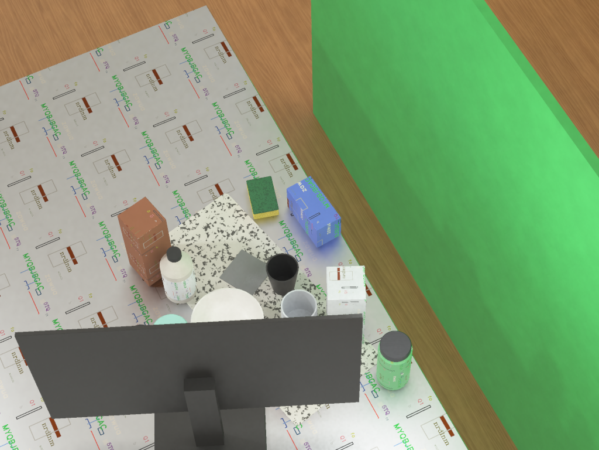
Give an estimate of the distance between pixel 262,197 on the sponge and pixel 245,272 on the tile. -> approximately 0.17 m
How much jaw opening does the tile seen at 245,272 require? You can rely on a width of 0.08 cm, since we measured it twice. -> I think there's been a mix-up: it looks like 0.08 m, not 0.08 cm.
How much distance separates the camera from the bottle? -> approximately 2.79 m
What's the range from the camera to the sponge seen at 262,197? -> approximately 2.98 m
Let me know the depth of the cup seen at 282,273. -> approximately 2.9 m
